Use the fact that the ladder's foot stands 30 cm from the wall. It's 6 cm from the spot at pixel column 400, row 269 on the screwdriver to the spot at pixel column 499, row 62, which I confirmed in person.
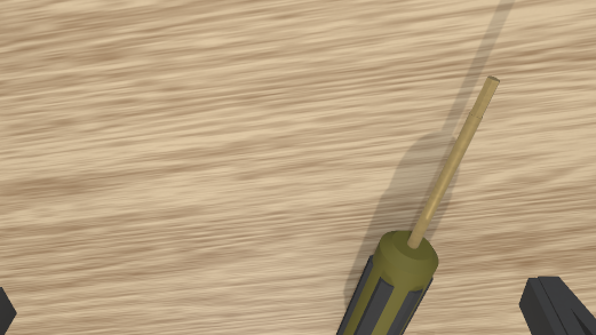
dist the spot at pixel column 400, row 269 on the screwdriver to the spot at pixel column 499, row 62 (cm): 6
